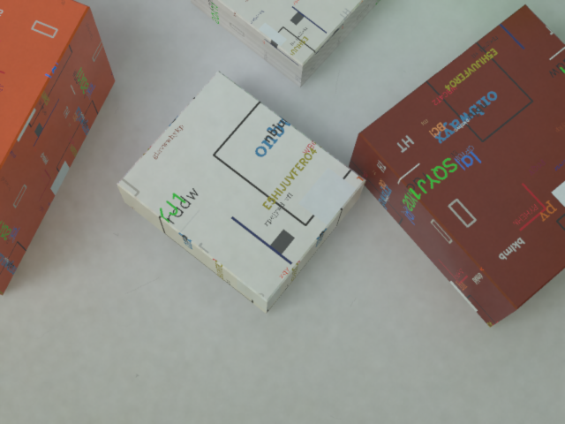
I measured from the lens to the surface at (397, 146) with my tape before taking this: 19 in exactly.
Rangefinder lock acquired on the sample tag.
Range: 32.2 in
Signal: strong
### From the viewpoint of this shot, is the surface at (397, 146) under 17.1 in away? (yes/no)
No.

